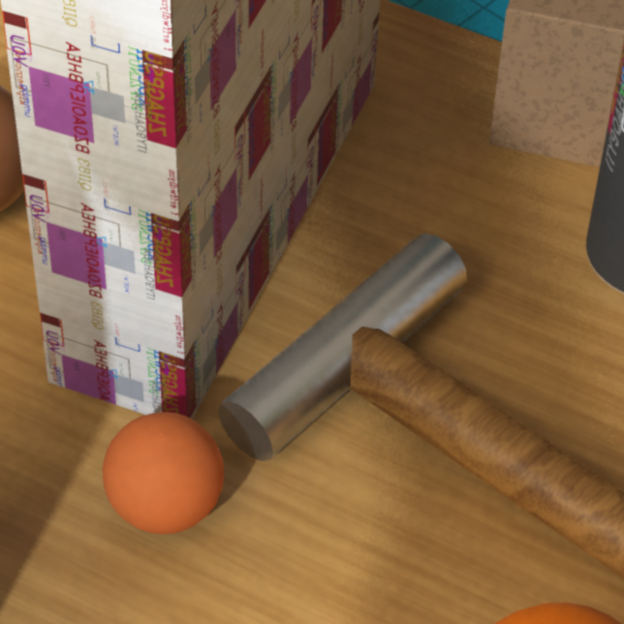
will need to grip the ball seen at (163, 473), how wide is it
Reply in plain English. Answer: 4.2 centimetres
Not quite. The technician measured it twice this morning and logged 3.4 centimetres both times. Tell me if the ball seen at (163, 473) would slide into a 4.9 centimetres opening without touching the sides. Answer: yep
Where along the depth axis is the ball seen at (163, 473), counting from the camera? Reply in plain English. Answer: Depth: 57.9 centimetres.
